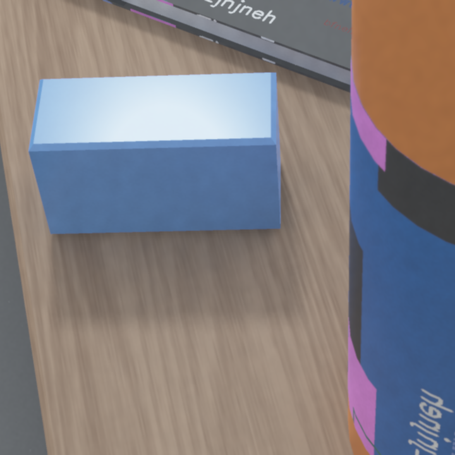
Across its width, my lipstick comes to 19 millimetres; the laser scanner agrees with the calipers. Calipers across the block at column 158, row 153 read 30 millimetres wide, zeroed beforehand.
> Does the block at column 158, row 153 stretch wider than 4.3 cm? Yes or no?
no
